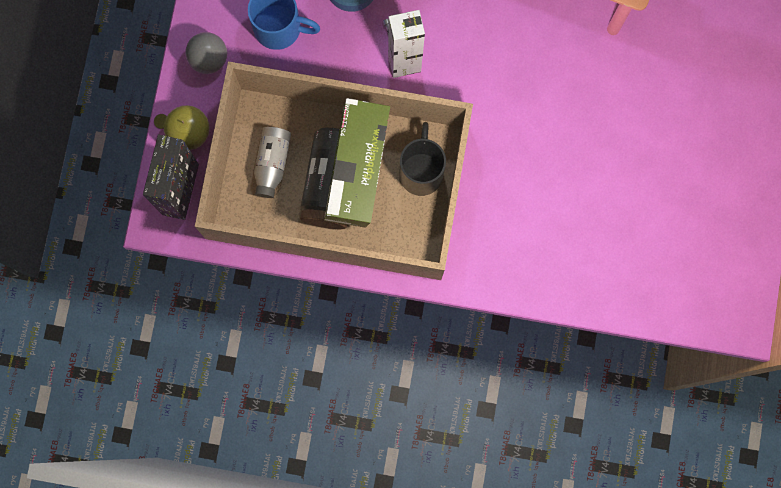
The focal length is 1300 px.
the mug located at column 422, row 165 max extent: 0.12m.
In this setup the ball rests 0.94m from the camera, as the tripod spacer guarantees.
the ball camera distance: 0.94m.
